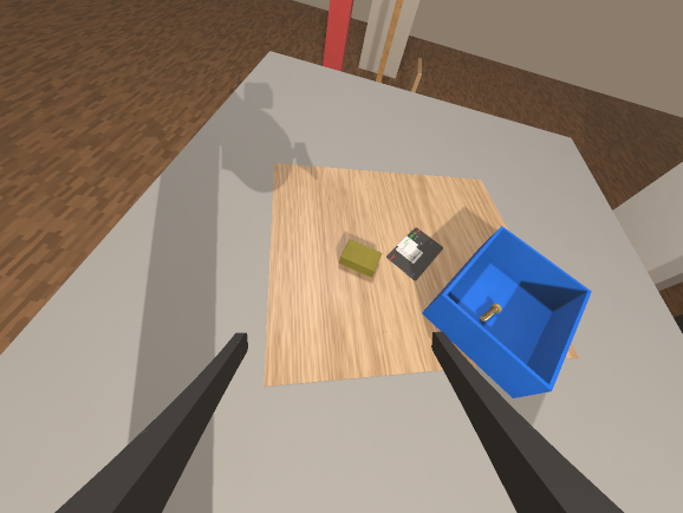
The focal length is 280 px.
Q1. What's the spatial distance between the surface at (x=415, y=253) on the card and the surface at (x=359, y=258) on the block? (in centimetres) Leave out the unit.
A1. 9.7

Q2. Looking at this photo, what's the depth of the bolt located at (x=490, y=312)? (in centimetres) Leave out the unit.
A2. 36.2

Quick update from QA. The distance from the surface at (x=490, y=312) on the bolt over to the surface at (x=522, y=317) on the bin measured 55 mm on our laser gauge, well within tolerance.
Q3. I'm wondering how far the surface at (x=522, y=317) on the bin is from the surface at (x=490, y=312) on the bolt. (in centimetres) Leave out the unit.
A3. 5.5

